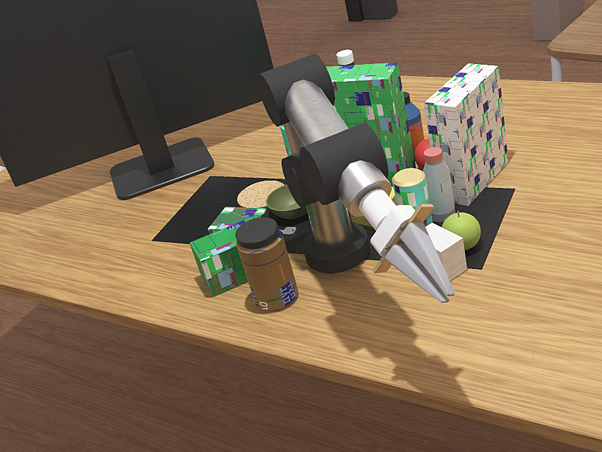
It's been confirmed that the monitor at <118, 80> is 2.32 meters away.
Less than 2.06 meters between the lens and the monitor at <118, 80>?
No
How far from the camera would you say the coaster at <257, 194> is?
2.26 meters
